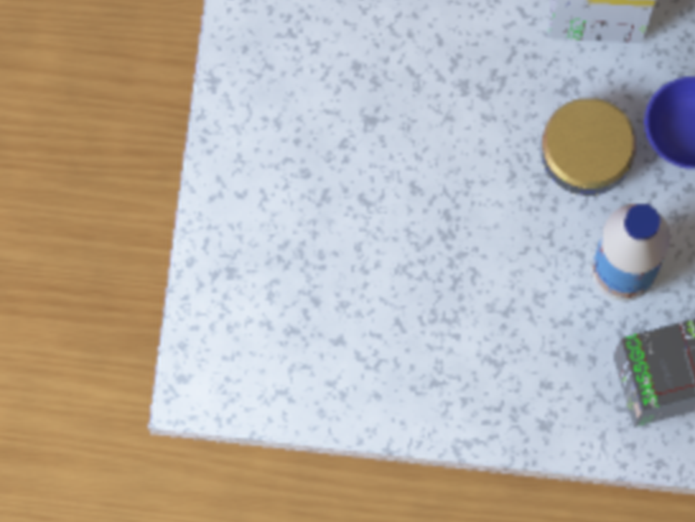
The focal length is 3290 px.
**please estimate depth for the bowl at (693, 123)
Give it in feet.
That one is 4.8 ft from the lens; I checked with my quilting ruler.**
4.8 ft.

